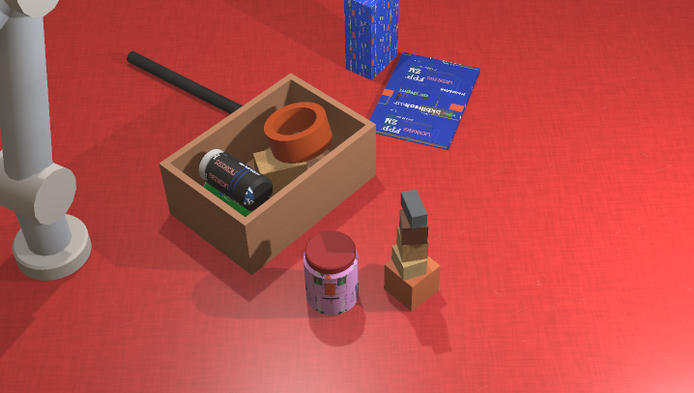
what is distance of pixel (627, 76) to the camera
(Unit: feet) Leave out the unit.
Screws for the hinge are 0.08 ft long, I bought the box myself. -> 6.3
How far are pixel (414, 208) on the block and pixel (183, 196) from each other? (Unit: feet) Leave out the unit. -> 1.3
